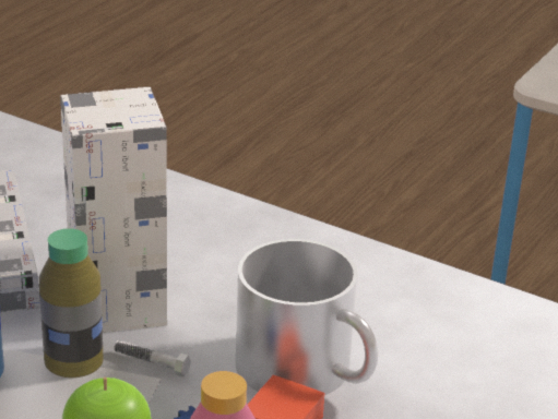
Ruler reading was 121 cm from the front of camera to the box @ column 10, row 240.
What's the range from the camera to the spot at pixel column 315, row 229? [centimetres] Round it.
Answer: 131 cm
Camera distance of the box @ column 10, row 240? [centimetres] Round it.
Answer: 121 cm
